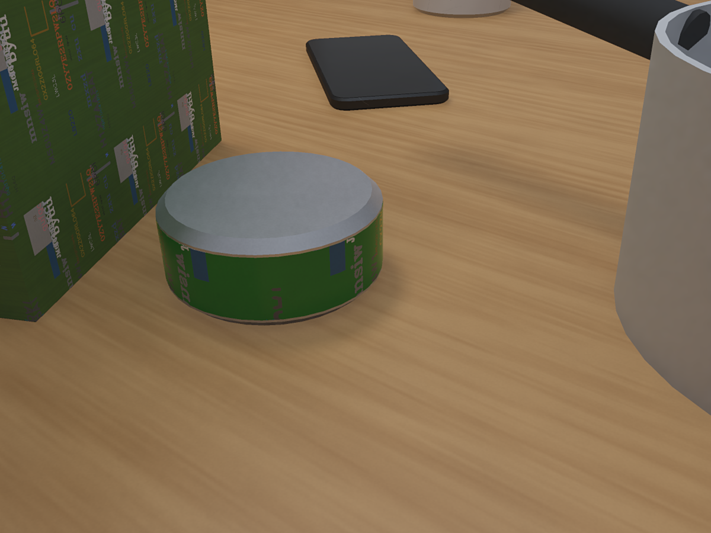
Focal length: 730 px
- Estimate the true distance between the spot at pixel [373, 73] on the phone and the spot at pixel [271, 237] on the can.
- approx. 28.8 cm
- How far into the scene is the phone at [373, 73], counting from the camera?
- approx. 50 cm
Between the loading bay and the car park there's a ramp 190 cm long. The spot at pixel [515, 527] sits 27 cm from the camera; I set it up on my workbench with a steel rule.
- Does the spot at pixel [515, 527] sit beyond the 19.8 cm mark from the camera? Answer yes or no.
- yes
